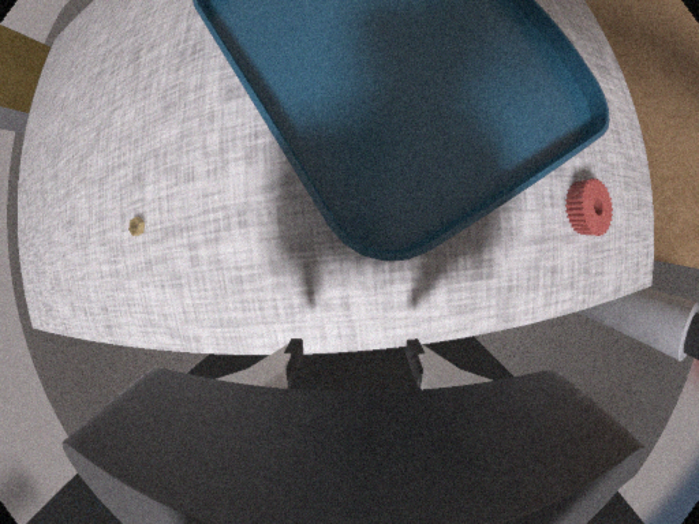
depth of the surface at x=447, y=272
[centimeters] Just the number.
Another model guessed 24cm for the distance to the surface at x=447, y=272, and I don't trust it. 15.3
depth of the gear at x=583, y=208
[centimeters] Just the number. 12.5
